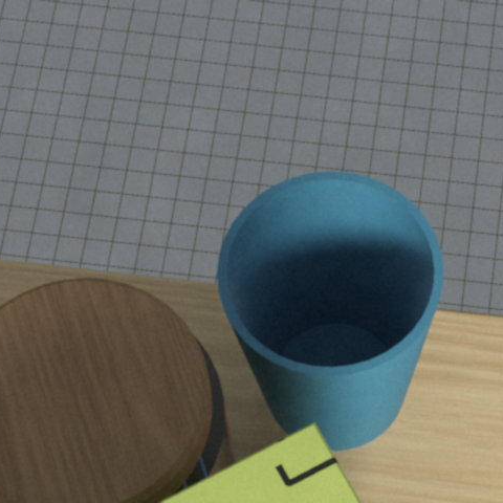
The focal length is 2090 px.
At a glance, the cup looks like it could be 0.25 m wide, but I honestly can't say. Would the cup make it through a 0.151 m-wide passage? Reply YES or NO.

YES

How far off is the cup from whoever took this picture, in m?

0.749 m, roughly.

